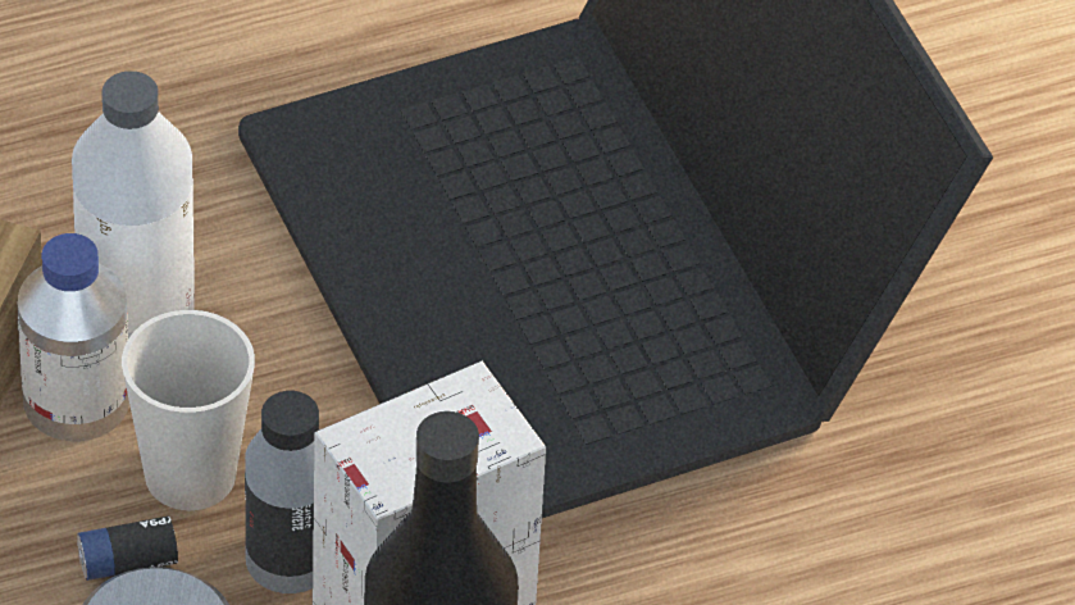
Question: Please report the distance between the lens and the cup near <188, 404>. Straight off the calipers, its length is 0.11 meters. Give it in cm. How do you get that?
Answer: Real size = 11.0 cm (your figure)
Opposite edges: (188, 310), (188, 509)
Apparent size = 509 - 310 = 199 px
Focal length ~ 5430 px
Distance from the camera = focal length * real size / apparent size = 5430 * 11.0 / 199 = 300.2 cm
